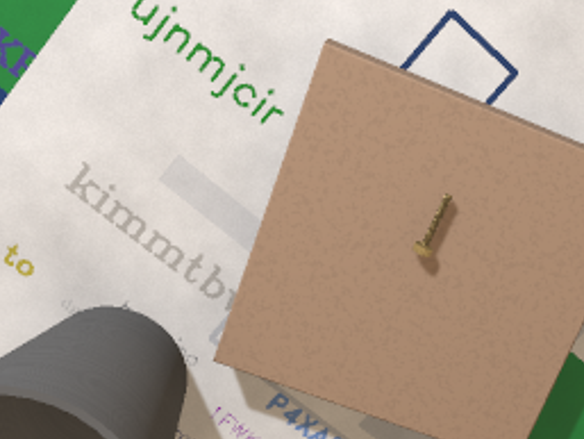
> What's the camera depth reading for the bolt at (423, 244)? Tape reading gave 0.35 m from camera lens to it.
0.35 m
